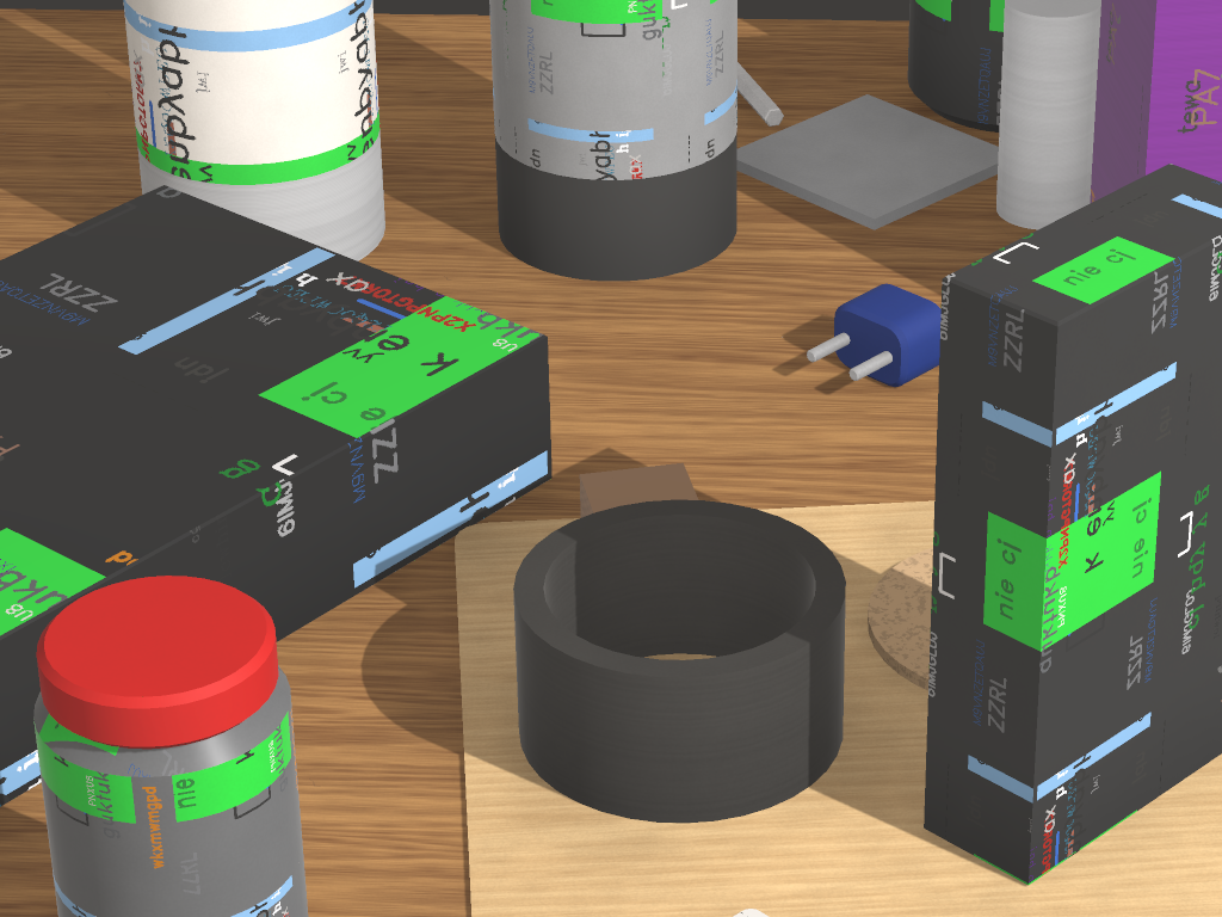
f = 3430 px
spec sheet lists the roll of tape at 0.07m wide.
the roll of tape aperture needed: 0.07m
